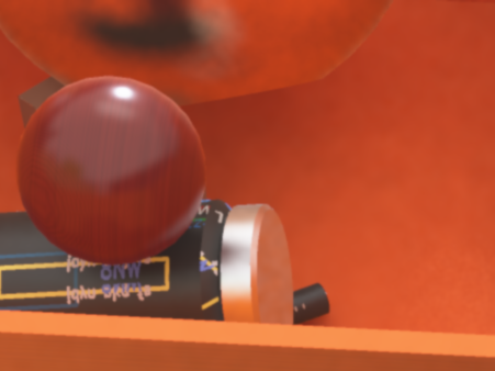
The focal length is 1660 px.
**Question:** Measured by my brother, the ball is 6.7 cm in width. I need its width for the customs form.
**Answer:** 6.7 cm

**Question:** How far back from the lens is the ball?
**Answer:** 58.1 cm

